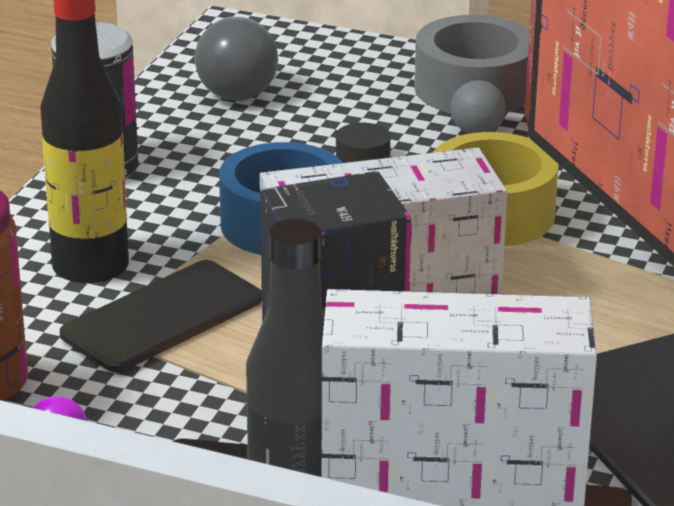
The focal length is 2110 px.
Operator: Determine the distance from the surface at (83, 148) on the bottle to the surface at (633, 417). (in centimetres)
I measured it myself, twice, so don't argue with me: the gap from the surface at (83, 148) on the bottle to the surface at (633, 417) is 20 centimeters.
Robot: It's 20 centimeters.
